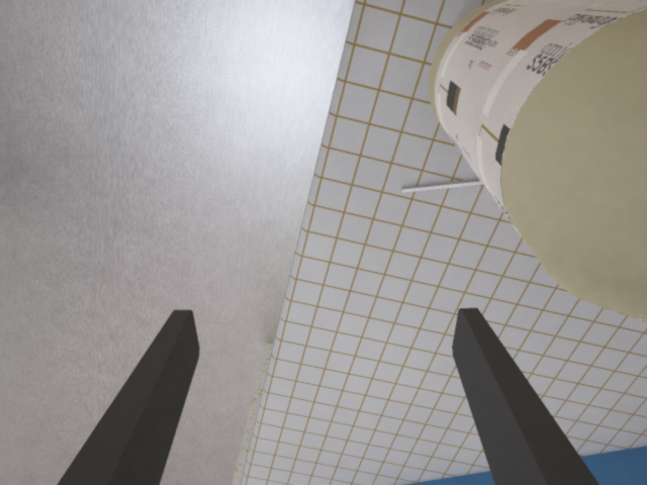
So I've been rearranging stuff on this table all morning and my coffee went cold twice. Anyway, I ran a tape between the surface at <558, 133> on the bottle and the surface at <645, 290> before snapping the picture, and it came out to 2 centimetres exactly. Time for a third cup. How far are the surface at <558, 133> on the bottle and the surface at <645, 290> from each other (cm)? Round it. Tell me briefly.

2 centimetres, going by the figure you gave.

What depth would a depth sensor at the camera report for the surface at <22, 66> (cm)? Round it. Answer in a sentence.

That's 63 centimetres.

